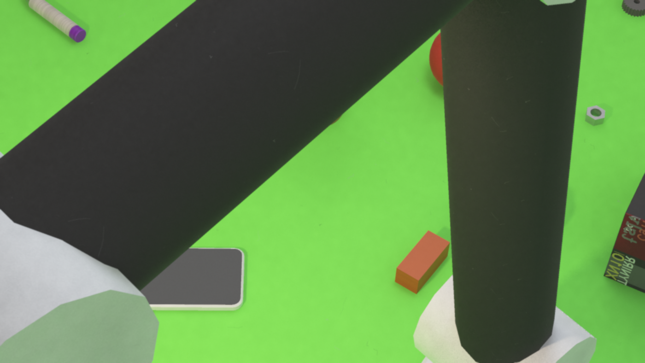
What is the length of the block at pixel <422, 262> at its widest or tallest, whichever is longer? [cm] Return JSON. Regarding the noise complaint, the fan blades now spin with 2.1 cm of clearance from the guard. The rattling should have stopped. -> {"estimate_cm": 6.2}
